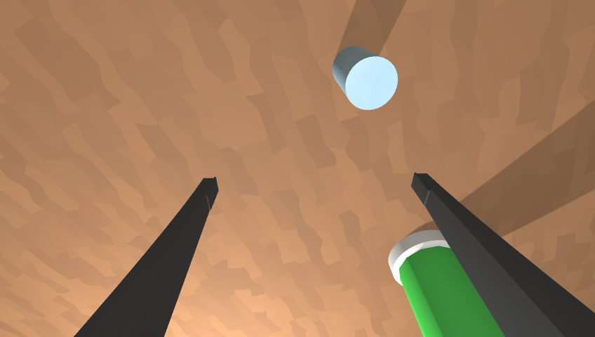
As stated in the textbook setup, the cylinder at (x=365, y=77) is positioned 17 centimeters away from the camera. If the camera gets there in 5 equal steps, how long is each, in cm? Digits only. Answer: 3.4
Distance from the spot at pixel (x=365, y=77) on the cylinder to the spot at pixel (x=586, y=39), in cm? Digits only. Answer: 21.1
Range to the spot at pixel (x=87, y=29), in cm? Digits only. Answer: 21
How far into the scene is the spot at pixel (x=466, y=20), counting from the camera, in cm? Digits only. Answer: 21.1
